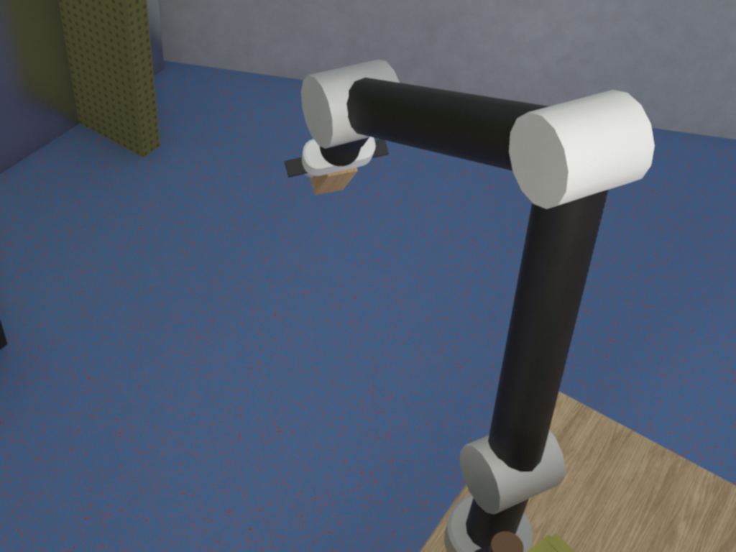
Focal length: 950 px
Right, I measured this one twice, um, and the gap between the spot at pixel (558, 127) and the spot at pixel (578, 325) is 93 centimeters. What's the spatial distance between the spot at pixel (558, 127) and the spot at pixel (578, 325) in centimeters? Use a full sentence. A string stretched from the spot at pixel (558, 127) to the spot at pixel (578, 325) would measure 93 centimeters.
